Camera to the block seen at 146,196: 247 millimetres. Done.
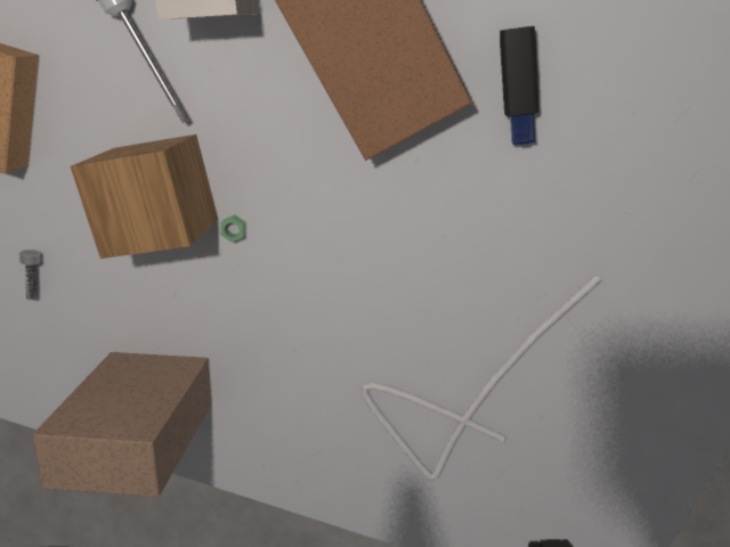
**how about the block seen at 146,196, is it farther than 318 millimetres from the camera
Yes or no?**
No.

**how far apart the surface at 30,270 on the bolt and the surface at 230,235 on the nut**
90 millimetres.

